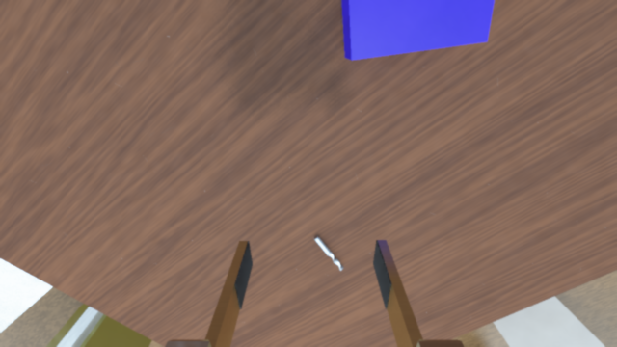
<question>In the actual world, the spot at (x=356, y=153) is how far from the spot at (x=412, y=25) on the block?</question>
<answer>133 mm</answer>
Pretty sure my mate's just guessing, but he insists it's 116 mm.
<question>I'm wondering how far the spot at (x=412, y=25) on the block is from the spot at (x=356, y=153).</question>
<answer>133 mm</answer>
